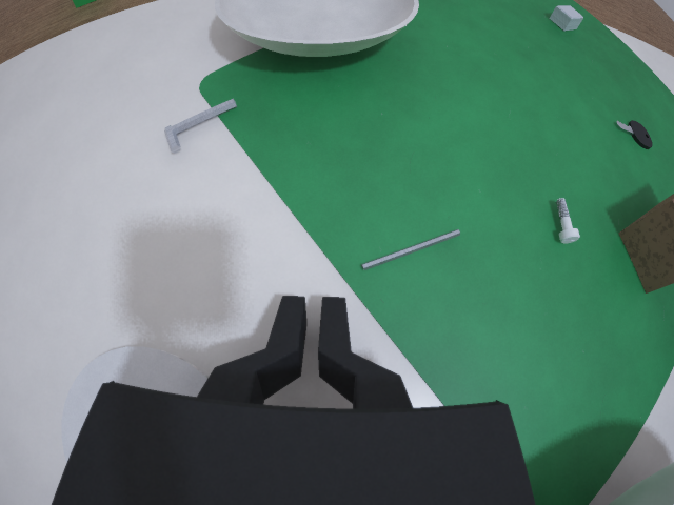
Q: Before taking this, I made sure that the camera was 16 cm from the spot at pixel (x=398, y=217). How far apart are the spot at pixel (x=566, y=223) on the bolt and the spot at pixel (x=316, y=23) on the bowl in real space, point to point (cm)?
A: 20.5 cm
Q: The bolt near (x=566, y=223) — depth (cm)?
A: 15.6 cm
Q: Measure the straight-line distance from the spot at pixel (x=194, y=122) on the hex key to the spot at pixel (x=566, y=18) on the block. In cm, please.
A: 34.8 cm
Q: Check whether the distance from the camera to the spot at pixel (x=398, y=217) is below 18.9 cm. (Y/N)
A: Y
